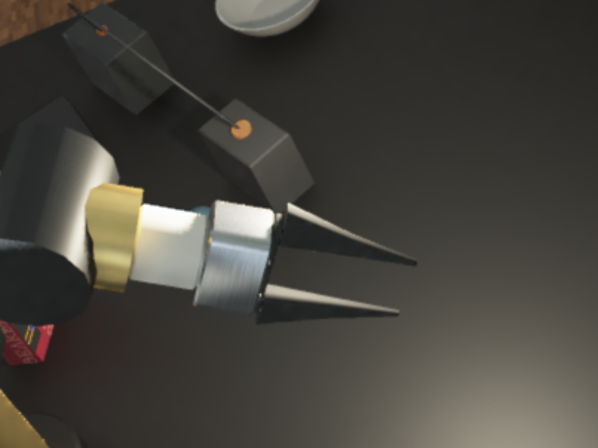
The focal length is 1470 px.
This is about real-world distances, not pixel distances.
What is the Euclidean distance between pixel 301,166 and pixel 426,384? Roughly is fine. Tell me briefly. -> Somewhere around 0.3 meters.
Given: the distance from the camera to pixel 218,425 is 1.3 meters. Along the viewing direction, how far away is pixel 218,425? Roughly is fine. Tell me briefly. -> Based on your figure, 1.3 meters.
